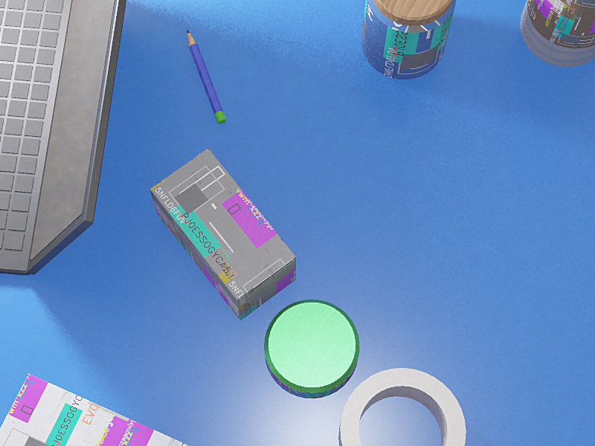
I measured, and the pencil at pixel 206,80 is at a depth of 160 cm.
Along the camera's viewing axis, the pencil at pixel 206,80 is 160 cm out.
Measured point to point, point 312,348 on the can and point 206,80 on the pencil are 38 cm apart.
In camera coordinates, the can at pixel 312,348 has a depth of 145 cm.
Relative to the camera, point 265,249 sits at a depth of 144 cm.
